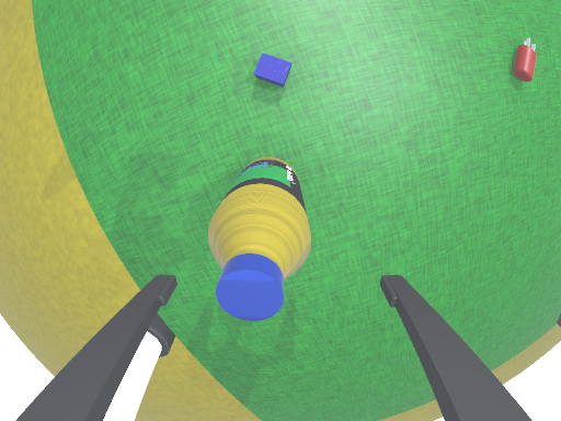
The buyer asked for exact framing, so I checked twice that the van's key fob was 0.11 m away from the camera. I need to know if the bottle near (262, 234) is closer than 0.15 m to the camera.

yes

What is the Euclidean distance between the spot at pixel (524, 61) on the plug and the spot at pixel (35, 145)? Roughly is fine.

2.09 m

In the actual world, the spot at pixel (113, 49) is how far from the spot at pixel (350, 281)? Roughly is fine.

0.4 m

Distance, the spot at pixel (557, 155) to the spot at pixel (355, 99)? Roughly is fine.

0.38 m

